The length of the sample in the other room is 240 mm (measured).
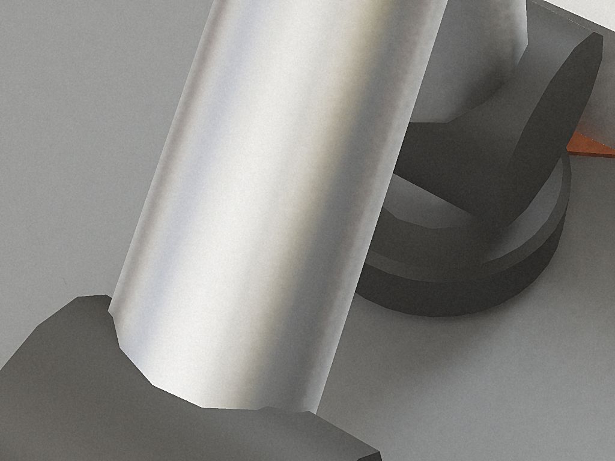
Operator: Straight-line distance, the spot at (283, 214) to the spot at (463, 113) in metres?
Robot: 0.218 metres
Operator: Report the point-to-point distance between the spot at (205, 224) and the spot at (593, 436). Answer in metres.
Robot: 0.318 metres
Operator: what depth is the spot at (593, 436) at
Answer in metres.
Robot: 0.826 metres
